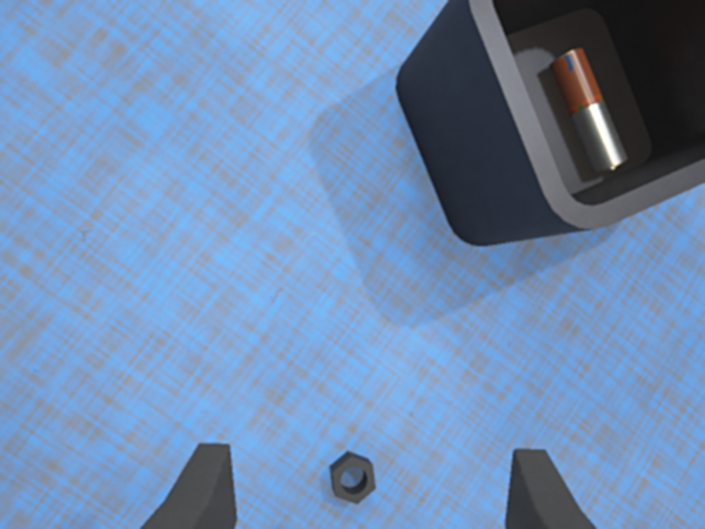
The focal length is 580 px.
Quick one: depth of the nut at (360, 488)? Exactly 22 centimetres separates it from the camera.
22 centimetres
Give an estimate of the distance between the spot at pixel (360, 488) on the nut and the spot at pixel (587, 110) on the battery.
17 centimetres
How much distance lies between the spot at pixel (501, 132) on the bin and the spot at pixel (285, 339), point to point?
11 centimetres
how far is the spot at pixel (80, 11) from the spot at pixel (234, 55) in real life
6 centimetres
